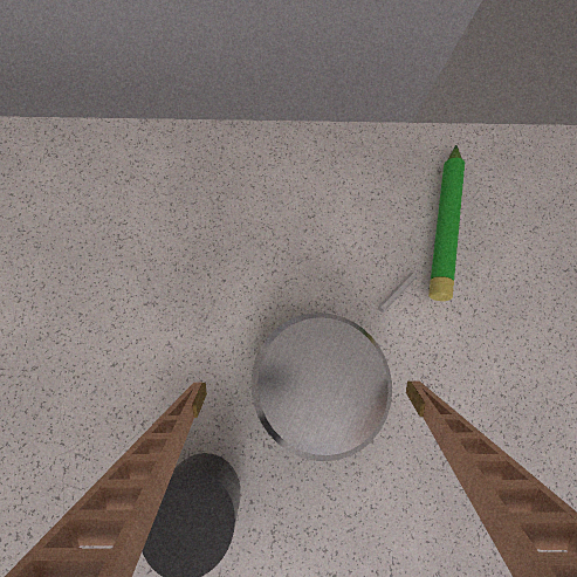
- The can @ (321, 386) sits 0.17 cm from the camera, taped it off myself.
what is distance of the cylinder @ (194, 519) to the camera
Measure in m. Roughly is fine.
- About 0.15 m from the camera.
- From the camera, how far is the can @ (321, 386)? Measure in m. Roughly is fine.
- Roughly 0.17 m. The 0.17 cm figure must have the wrong number or unit.
